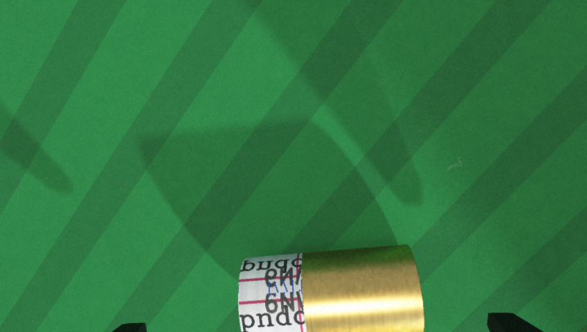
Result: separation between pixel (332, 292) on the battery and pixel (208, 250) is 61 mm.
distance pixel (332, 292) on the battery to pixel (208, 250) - 61 mm
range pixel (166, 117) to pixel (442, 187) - 113 mm
